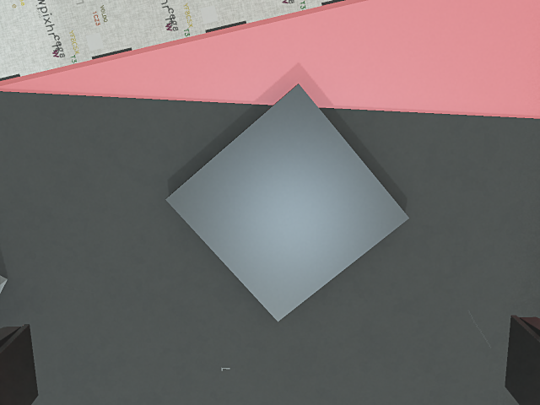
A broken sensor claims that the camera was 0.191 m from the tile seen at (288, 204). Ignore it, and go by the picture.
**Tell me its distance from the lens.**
0.197 m

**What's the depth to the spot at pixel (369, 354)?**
0.218 m

